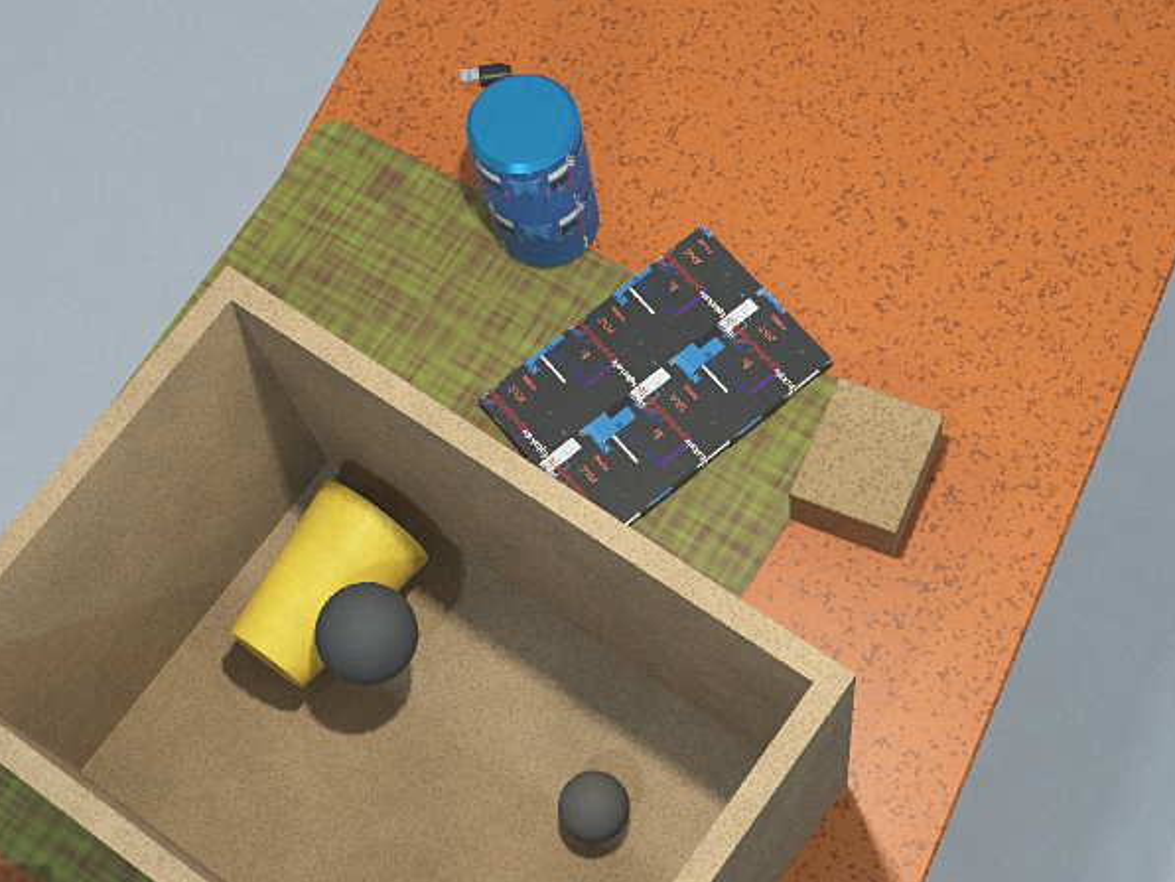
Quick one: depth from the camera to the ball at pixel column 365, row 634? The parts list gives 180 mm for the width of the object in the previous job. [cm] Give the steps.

True size ≈ 5.4 cm
Edges: (316, 633), (416, 633)
Apparent size = 416 - 316 = 100 px
Focal length ≈ 2000 px
Distance = focal length · true size / apparent size = 2000 · 5.4 / 100 = 108.0 cm
